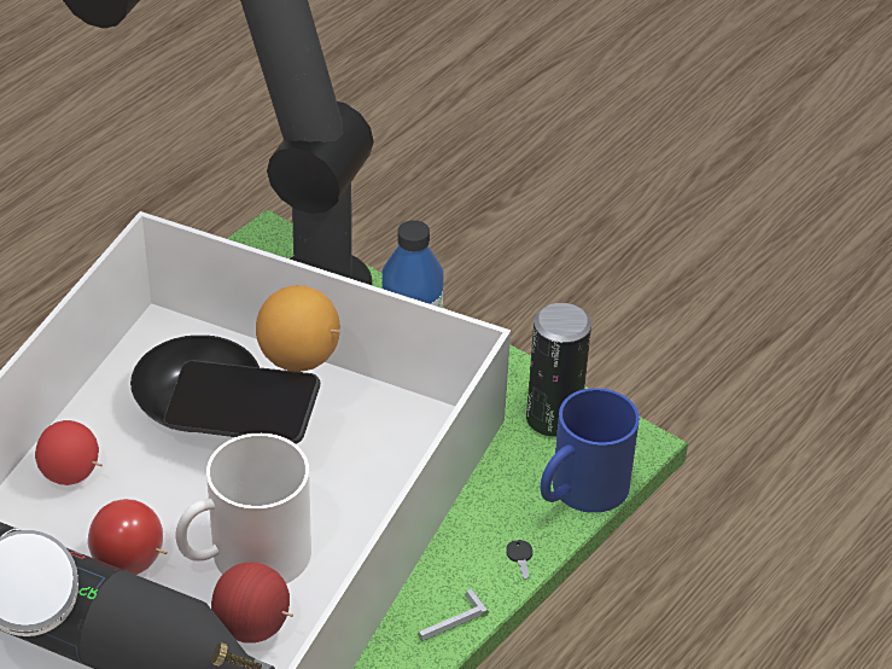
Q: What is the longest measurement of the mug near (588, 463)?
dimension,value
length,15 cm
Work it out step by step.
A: True span: about 15.0 cm (from the question)
So the length is 15.0 cm.
